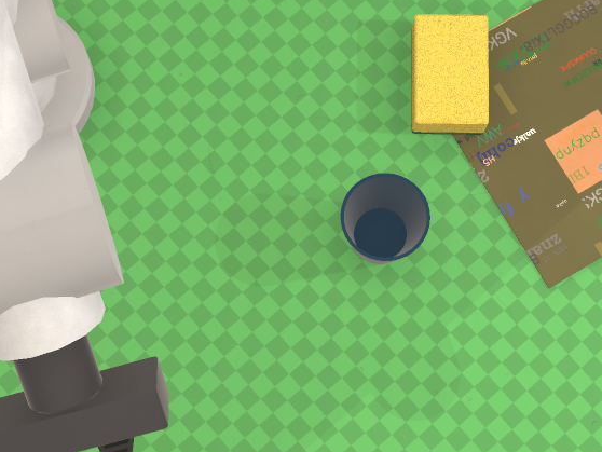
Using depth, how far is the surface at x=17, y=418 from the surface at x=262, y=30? ~53 cm
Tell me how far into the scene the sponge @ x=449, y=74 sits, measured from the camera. ~142 cm
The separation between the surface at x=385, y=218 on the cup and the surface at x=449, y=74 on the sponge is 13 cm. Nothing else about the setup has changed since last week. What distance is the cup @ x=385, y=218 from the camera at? ~137 cm
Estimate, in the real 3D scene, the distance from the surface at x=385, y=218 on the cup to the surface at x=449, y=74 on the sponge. 13 cm
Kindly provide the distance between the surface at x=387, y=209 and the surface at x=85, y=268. ~47 cm
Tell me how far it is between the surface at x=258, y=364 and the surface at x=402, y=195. ~18 cm
